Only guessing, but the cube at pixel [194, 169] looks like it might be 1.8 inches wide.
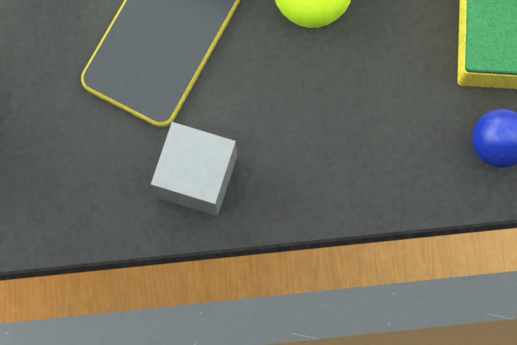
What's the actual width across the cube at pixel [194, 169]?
~2.1 inches
